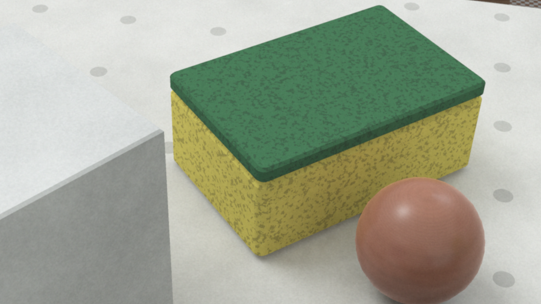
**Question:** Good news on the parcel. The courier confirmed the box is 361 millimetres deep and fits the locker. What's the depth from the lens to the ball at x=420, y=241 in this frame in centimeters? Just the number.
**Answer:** 27.4

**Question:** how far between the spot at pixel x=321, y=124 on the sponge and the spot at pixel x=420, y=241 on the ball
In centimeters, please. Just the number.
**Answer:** 5.4

